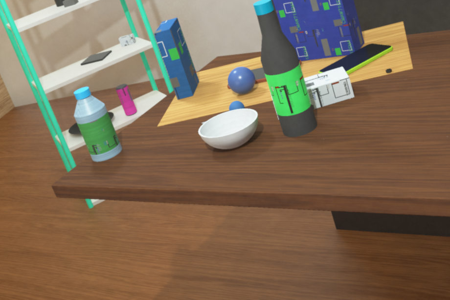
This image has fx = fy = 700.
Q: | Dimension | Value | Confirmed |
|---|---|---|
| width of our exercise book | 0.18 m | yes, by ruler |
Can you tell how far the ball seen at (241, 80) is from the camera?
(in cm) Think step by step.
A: Real size ≈ 5.5 cm
Endpoints: (228, 80), (255, 80)
Size in the image = 255 − 228 = 27 px
Depth = focal length × real size ÷ size in the image = 700 × 5.5 ÷ 27 = 142.6 cm
